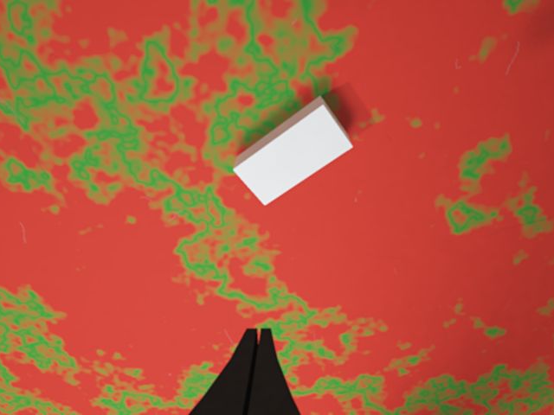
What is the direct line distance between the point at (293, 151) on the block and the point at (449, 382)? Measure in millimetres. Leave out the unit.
220

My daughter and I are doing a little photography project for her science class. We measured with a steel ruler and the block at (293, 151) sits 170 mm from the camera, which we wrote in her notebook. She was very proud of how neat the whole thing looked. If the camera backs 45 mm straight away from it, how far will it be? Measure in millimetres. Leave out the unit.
215

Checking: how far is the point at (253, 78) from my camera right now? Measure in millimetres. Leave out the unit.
170

